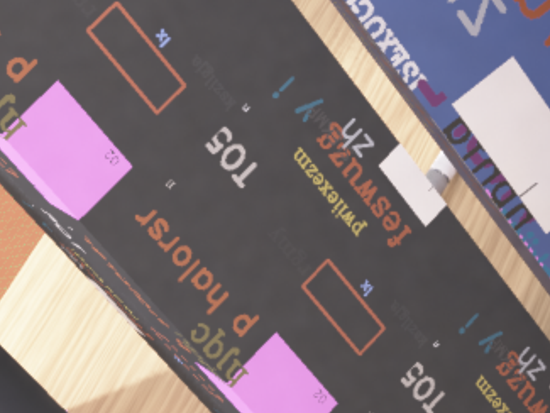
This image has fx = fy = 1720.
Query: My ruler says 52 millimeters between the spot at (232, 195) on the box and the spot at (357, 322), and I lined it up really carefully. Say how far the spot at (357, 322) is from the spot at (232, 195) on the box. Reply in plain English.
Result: I get 52 millimeters.
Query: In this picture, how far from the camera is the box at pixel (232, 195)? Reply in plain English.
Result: The depth is 422 millimeters.
